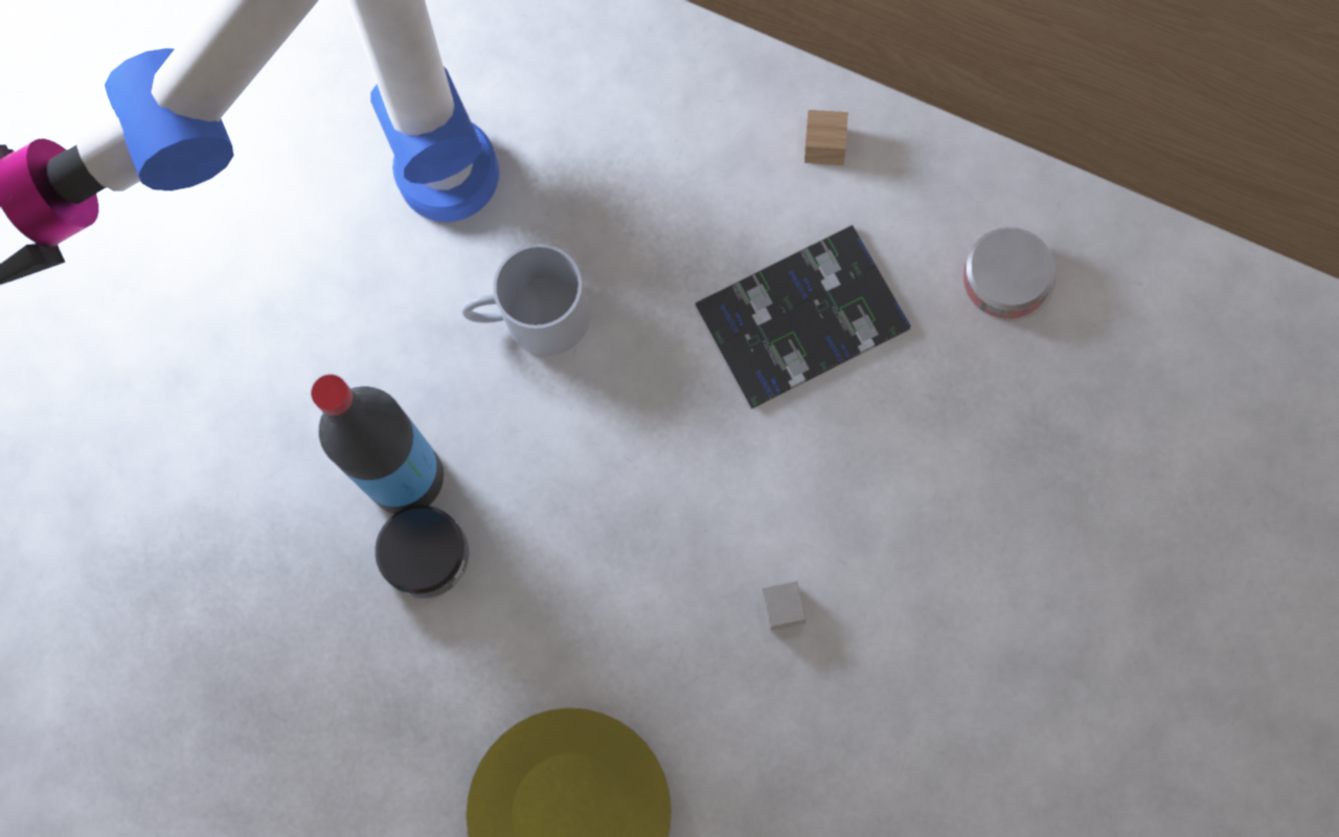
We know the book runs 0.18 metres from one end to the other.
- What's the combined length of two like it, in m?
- 0.36 metres
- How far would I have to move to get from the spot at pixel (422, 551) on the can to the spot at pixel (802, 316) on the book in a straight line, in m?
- 0.45 metres
